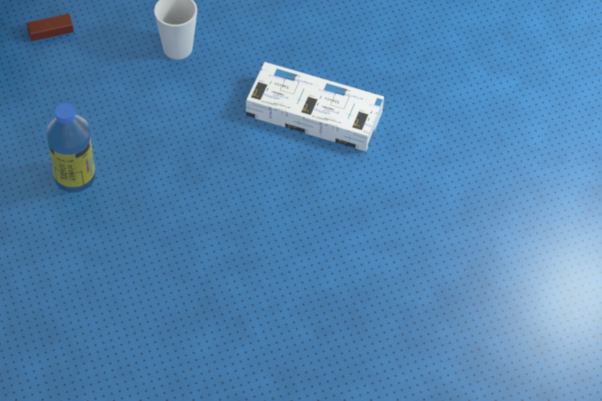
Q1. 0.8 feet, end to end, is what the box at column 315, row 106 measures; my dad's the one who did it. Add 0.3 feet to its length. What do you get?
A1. 1.1 feet.

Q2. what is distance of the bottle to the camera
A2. 8.9 feet.

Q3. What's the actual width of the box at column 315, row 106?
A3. 0.4 feet.

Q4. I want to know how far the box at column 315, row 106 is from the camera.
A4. 9.4 feet.

